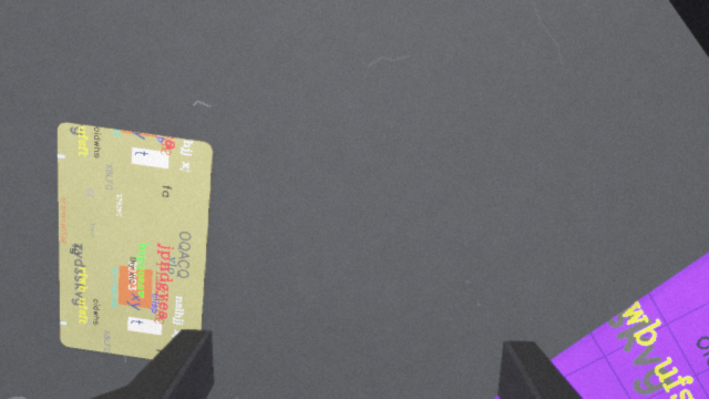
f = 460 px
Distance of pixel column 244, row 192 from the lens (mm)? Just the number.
161

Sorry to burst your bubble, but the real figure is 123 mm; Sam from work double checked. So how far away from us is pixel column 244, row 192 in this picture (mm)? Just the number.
123

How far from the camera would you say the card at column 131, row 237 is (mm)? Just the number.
127

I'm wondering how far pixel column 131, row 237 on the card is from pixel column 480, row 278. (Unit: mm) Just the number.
96

